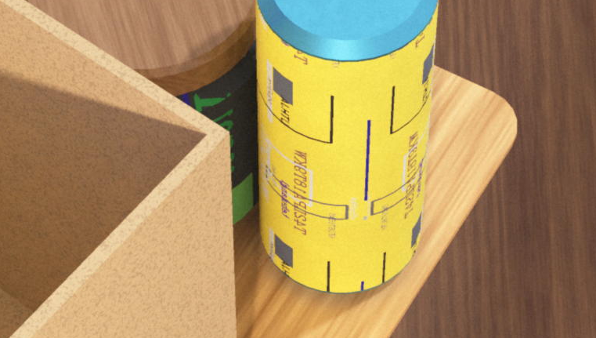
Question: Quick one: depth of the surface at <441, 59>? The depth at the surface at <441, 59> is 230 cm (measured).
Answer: That's 230 cm.

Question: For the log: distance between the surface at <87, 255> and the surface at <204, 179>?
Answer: I get 13.9 cm.

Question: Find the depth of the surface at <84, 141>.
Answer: The depth is 92.1 cm.

